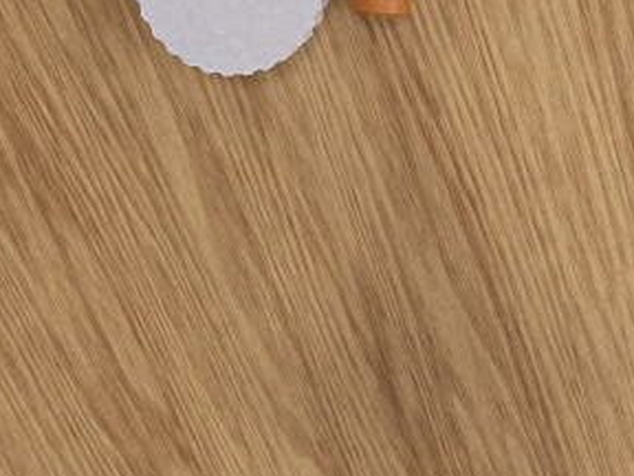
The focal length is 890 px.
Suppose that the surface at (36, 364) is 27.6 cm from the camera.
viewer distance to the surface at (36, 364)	27.6 cm
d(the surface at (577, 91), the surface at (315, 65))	7 cm
